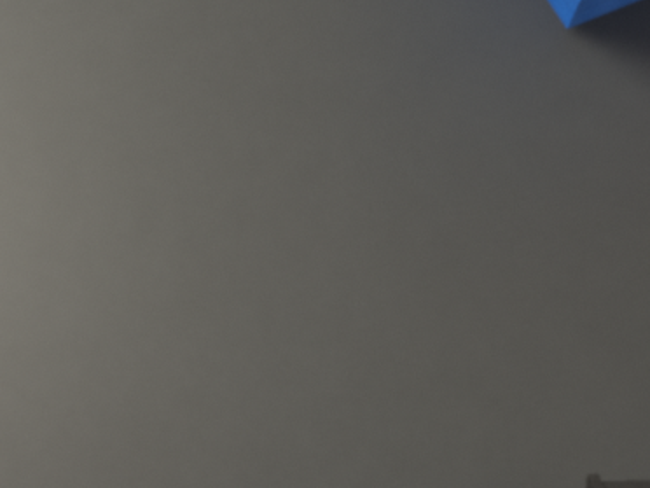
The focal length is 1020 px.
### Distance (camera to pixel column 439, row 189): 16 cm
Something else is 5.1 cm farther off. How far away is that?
21.1 cm

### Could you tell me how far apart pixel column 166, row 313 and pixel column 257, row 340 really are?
1.4 cm

